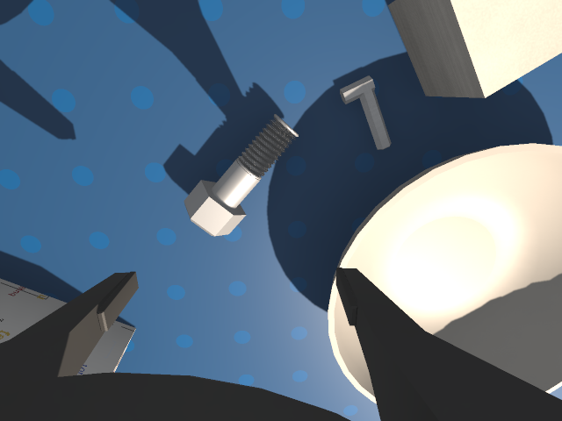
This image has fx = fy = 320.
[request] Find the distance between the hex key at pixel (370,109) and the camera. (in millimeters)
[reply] 159 mm
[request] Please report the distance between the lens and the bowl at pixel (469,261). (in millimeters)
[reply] 196 mm
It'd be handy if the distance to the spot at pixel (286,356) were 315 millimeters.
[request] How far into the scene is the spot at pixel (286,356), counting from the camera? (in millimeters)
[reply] 219 mm
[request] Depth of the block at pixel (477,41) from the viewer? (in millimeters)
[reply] 114 mm
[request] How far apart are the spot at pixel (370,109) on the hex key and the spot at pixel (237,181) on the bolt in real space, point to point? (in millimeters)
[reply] 74 mm
